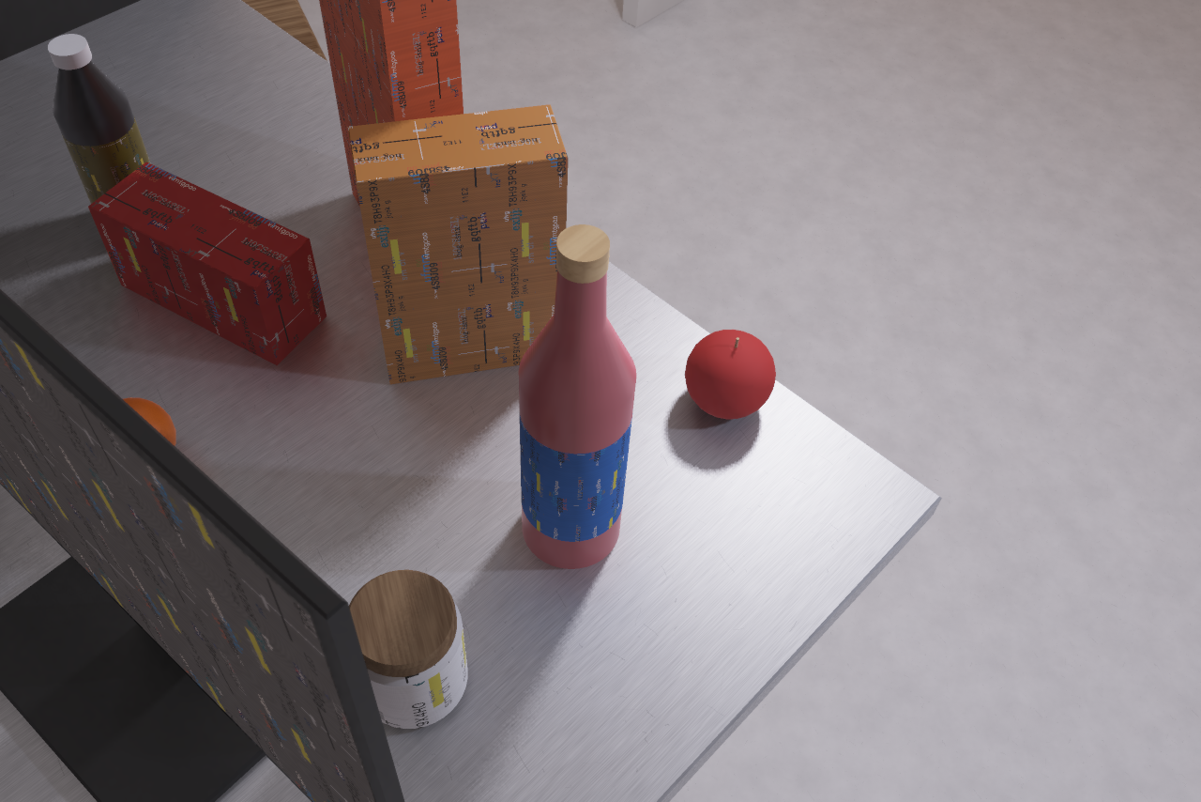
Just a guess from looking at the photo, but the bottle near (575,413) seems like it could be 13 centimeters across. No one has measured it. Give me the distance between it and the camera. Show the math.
Actual span ≈ 7.2 cm
Endpoints: (519, 396), (633, 396)
Apparent span = 633 - 519 = 114 px
Focal length ≈ 1110 px
Depth = focal length × actual span / apparent span = 1110 × 7.2 / 114 = 70.1 cm
